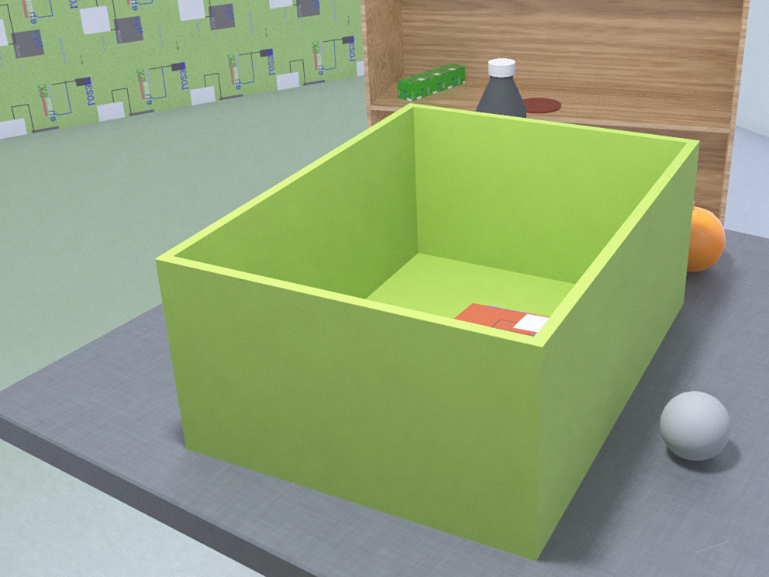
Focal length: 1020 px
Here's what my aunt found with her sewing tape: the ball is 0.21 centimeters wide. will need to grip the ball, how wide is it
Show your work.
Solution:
0.21 centimeters can't be right, so I'll go by the picture.
Distance from the camera ≈ 76.7 cm
Opposite edges: (670, 401), (720, 451)
Size in the image = √((720 − 670)² + (451 − 401)²) = 71 px
Actual size = distance from the camera × size in the image ÷ focal length = 76.7 × 71 ÷ 1020 = 5.3 cm
